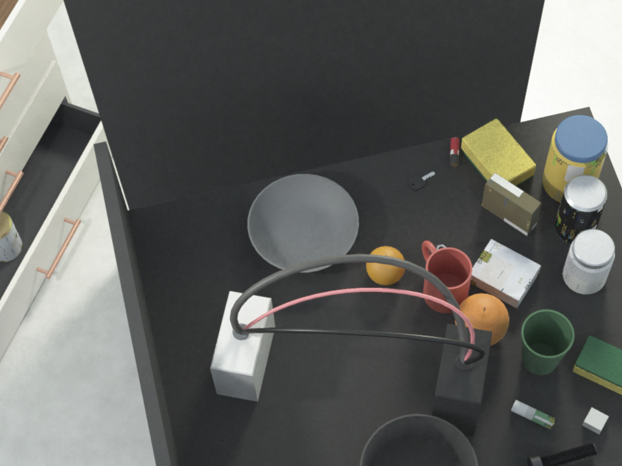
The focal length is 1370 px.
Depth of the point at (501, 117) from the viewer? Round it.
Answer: 9 feet
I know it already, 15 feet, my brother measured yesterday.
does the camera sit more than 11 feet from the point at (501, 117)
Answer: Yes
